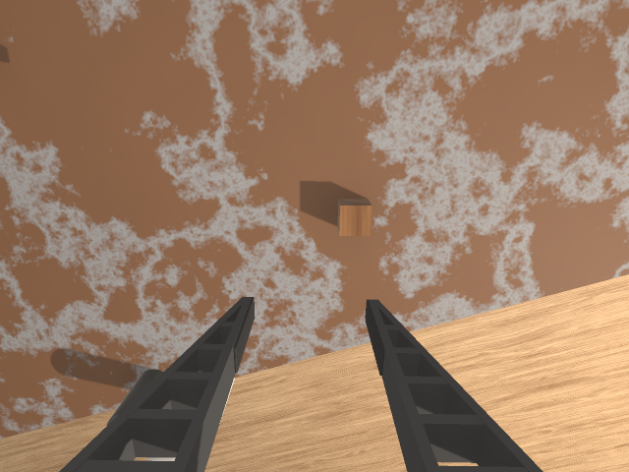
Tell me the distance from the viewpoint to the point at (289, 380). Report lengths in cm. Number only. 140.6
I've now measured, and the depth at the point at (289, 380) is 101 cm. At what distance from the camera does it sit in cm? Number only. 101
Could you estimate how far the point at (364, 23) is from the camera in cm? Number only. 20.7
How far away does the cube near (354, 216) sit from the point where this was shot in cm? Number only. 22.4
